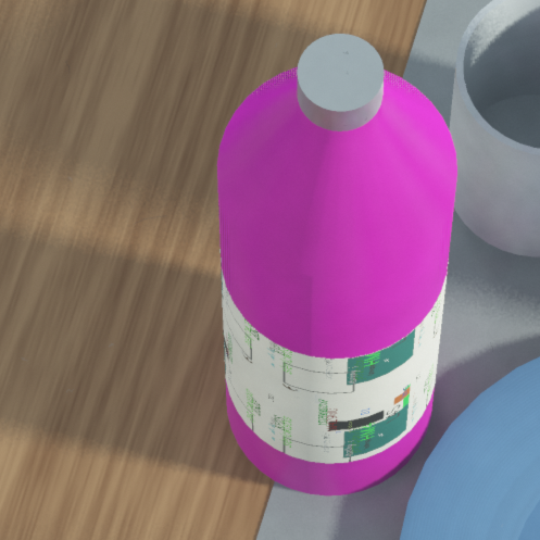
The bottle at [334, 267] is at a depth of 4.1 feet.
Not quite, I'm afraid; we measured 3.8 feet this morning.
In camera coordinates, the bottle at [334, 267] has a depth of 3.8 feet.
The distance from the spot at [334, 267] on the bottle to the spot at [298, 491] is 0.7 feet.
